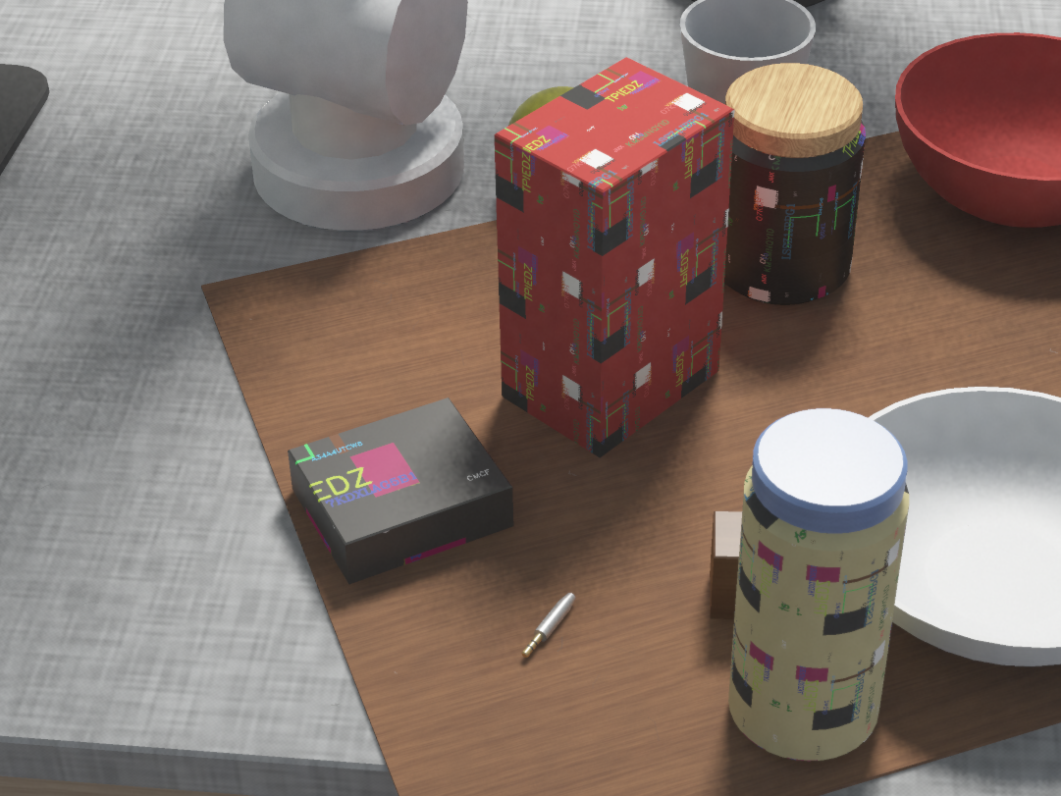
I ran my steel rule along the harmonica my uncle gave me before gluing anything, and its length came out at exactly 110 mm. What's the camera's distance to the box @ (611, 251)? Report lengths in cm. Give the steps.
Physical size ≈ 19.3 cm
Edges: (594, 453), (617, 62)
Apparent size = √((617 − 594)² + (453 − 62)²) = 392 px
Focal length ≈ 2100 px
Depth = focal length × physical size ÷ apparent size = 2100 × 19.3 ÷ 392 = 103.4 cm
